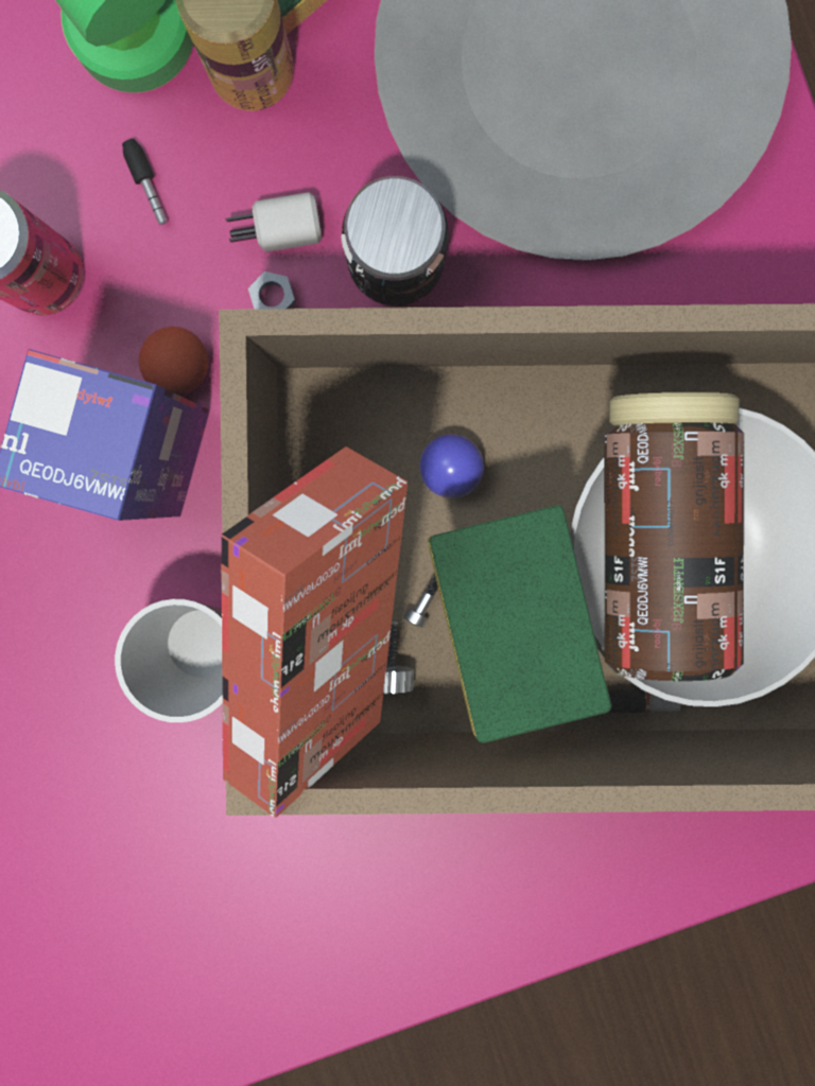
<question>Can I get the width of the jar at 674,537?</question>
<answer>71 millimeters.</answer>
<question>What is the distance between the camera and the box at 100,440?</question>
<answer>672 millimeters.</answer>
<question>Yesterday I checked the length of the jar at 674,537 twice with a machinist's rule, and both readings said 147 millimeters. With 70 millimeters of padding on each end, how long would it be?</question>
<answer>287 millimeters.</answer>
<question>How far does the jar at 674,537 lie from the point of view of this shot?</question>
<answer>686 millimeters.</answer>
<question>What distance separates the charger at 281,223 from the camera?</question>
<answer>828 millimeters.</answer>
